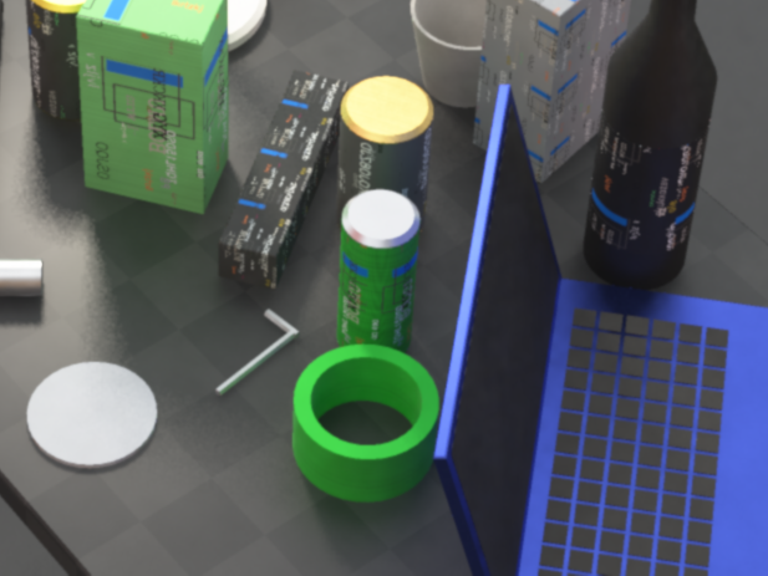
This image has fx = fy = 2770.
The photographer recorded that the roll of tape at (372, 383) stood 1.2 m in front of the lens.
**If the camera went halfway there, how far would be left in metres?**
0.6 m

